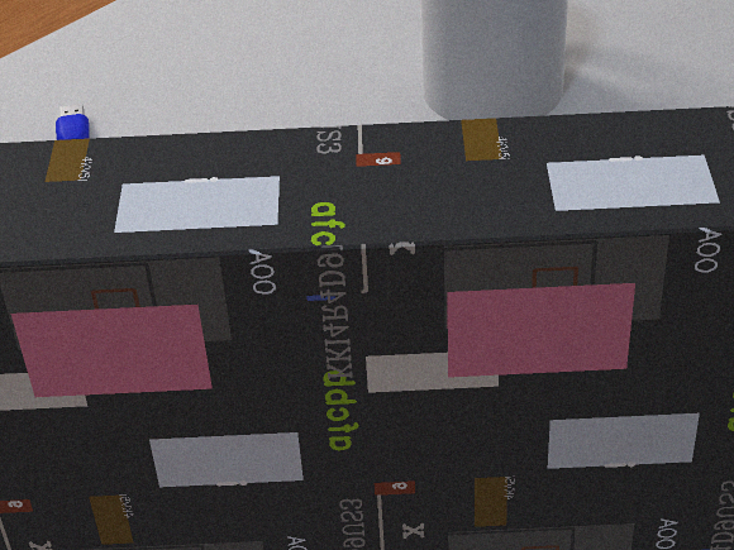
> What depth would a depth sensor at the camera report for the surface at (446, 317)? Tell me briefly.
Roughly 37.4 cm from the viewpoint.
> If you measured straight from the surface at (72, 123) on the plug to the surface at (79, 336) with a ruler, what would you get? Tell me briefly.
Around 37.5 cm.
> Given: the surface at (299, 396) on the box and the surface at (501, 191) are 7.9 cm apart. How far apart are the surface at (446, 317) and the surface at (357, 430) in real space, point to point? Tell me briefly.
4.8 cm
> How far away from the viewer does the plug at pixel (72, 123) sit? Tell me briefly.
That's 73.3 cm.
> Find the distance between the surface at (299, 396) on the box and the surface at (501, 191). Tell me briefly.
That's given as 7.9 cm.
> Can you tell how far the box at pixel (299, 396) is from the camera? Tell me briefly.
It's 39.3 cm away.
